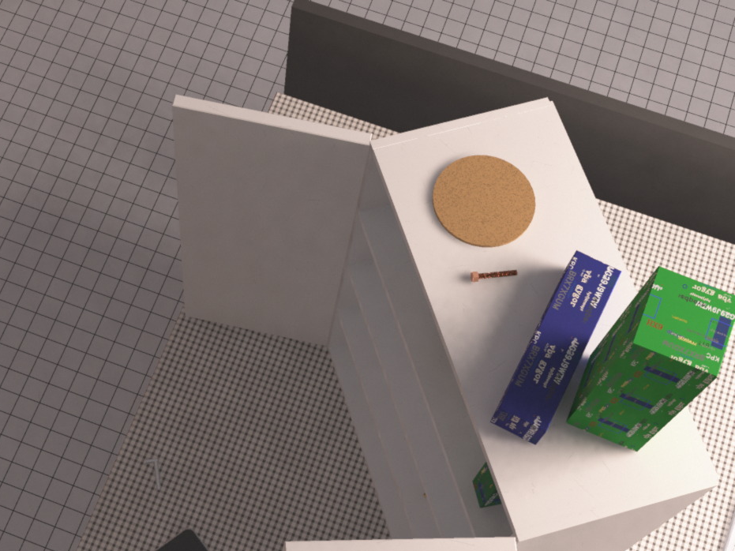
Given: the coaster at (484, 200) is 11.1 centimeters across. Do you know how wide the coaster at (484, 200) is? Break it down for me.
Real size = 11.1 cm (as stated)
Answer: 11.1 cm
